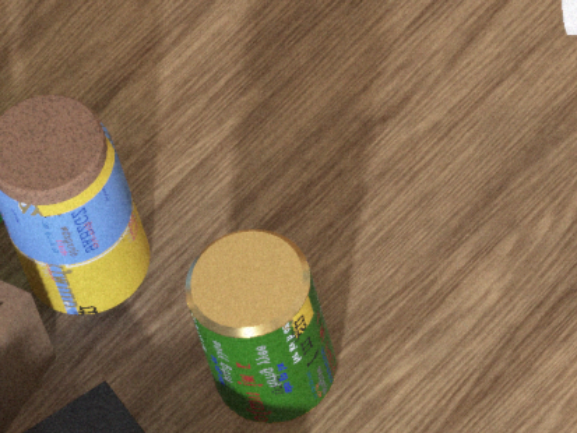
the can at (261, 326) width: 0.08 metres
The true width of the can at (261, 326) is 0.08 metres.
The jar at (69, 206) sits 2.86 metres from the camera.
